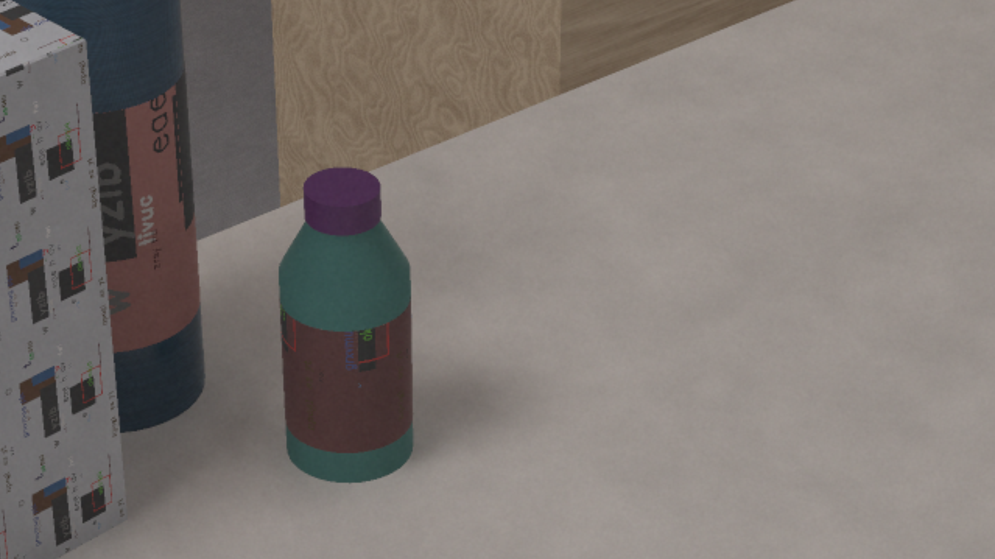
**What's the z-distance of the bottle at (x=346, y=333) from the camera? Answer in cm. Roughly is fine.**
Estimated at 121 centimeters.

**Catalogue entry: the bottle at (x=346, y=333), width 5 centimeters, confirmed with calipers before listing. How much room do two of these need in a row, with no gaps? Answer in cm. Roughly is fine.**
That comes to 10 centimeters.

